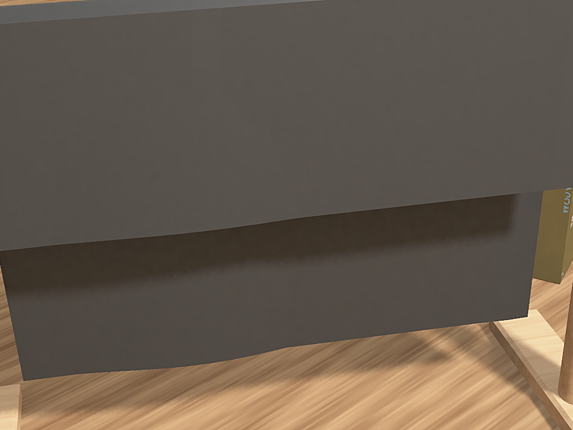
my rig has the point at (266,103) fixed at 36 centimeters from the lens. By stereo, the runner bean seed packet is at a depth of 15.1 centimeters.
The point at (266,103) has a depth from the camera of 36 centimeters.
